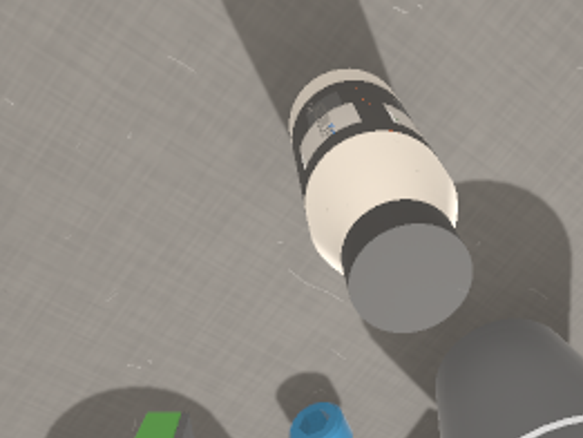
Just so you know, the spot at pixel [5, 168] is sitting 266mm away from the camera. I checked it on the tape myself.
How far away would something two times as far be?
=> 532mm.
